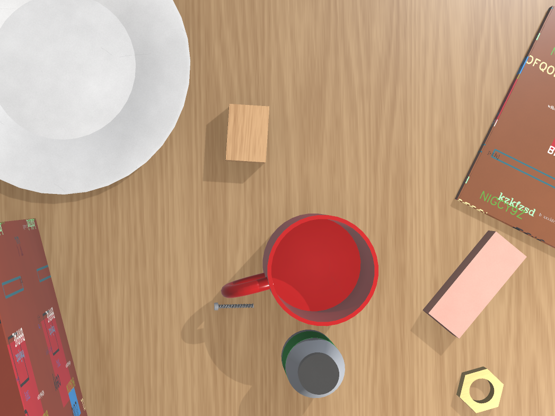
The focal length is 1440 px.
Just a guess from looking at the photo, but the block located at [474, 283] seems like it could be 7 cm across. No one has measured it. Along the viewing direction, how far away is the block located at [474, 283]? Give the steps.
True size ~ 3.6 cm
Endpoints: (457, 268), (492, 298)
Size in pixels = sqrt((492 - 457)**2 + (298 - 268)**2) = 46 px
Distance = focal length * true size / size in pixels = 1440 * 3.6 / 46 = 112.7 cm
